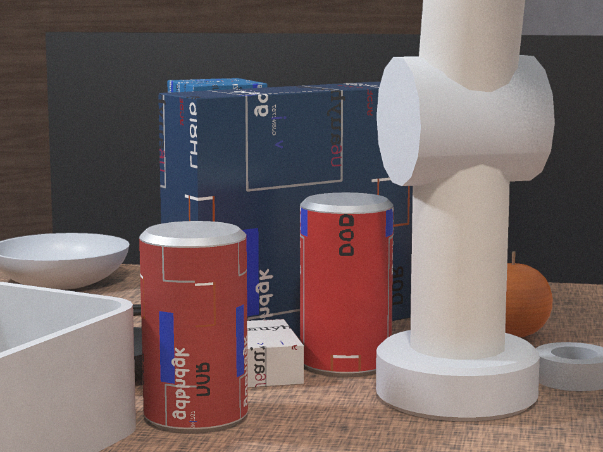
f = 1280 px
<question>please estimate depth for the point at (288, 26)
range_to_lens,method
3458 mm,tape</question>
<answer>3458 mm</answer>
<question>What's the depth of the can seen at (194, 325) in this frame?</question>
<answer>616 mm</answer>
